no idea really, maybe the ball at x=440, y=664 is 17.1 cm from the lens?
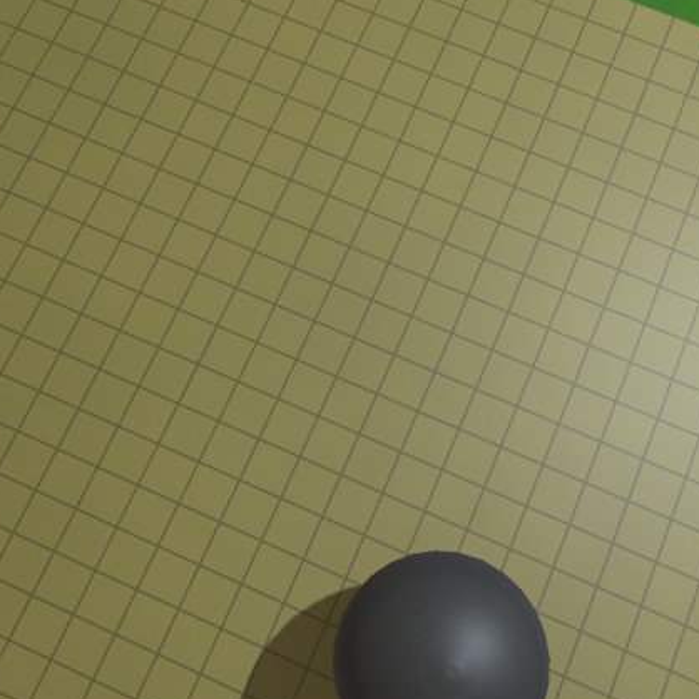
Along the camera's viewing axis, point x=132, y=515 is 19.3 cm out.
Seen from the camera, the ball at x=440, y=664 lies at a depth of 14.4 cm.
